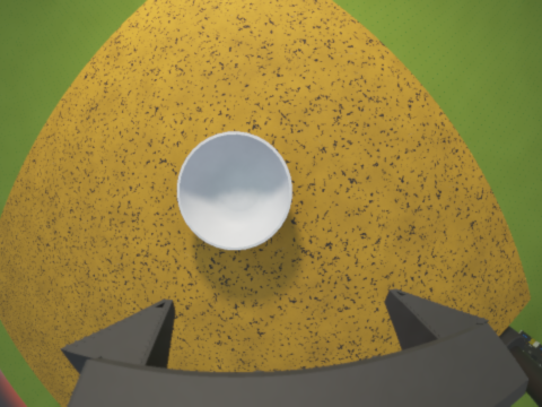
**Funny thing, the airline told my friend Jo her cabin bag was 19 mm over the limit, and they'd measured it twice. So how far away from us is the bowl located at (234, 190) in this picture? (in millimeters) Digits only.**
325

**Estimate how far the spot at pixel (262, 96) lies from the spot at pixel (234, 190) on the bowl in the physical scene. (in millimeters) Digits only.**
129

